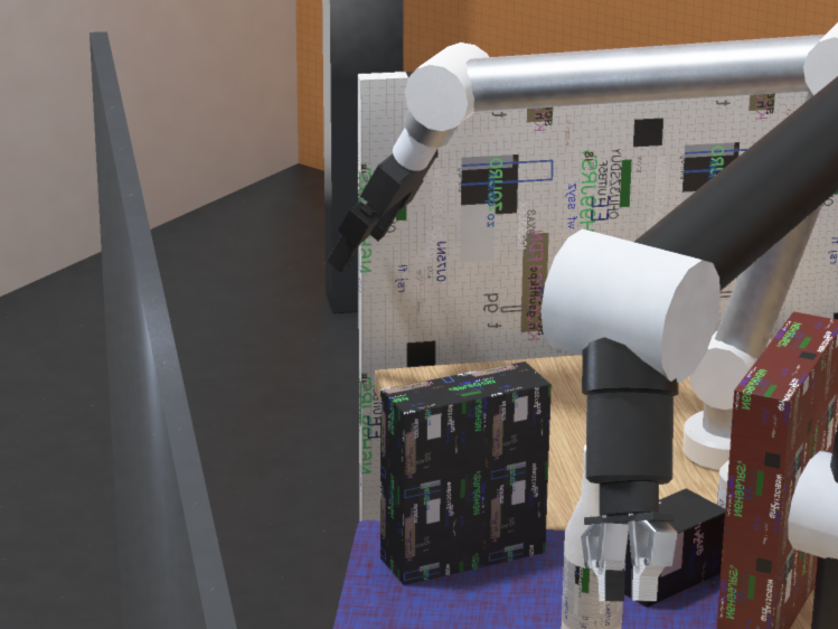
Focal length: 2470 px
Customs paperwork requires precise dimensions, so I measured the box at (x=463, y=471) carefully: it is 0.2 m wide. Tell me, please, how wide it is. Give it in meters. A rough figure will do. According to the information above, 0.2 m.
